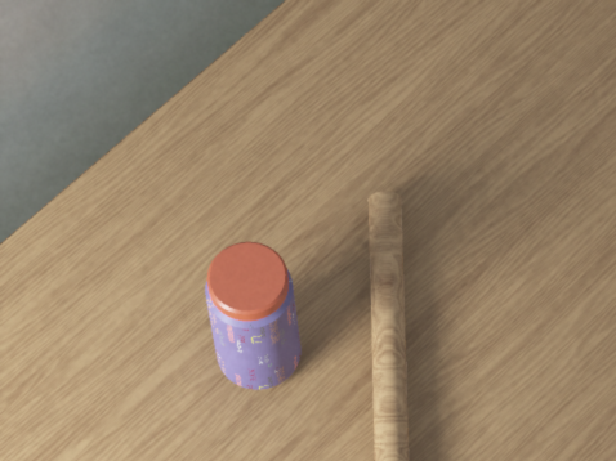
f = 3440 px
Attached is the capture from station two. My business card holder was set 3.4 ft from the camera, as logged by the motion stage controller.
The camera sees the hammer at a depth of 8.2 ft.
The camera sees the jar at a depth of 7.9 ft.
